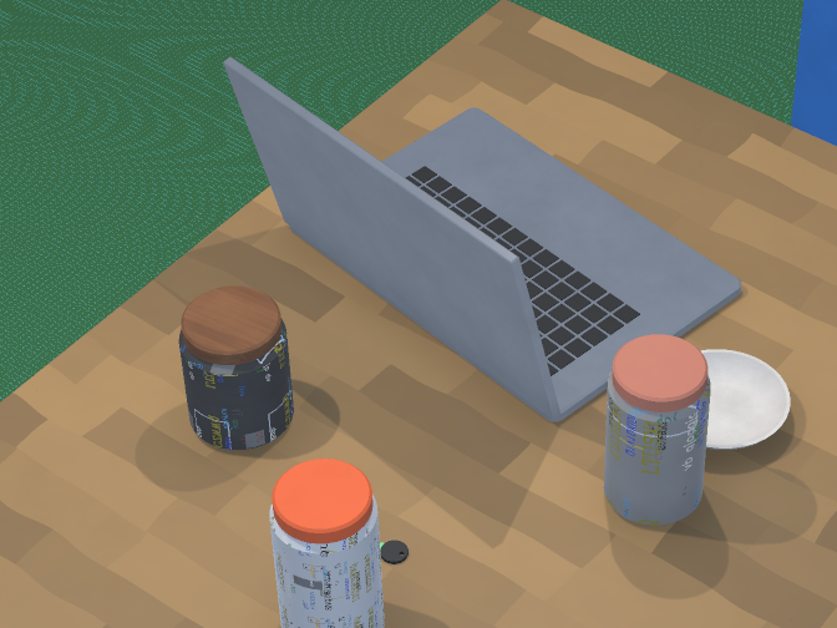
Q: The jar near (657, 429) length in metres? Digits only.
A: 0.15
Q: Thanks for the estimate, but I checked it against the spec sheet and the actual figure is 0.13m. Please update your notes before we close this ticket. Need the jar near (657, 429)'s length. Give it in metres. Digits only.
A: 0.13
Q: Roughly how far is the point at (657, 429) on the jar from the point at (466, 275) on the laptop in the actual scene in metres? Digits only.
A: 0.17
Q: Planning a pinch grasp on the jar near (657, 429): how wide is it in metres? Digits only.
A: 0.06
